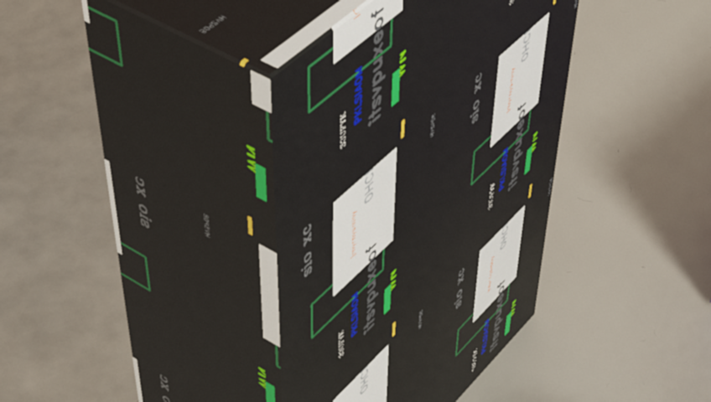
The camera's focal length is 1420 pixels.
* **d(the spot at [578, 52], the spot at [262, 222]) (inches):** 15.2
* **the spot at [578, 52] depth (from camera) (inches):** 28.7
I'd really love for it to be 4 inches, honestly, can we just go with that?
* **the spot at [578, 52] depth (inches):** 28.7
